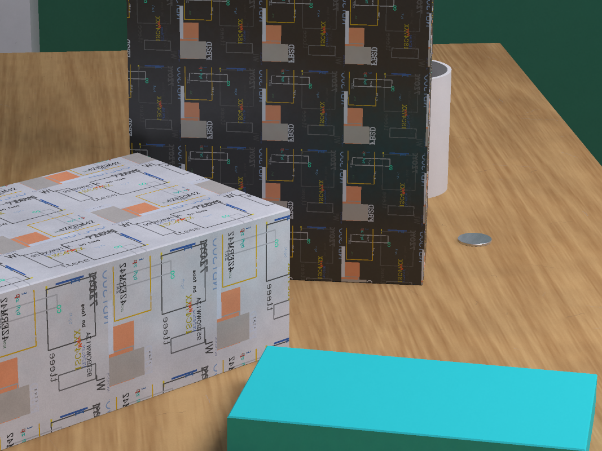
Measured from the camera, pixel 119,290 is 1135 mm away.
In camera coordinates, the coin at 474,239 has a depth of 1427 mm.
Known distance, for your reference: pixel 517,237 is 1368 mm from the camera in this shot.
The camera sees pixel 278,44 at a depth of 1237 mm.
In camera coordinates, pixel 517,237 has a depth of 1368 mm.
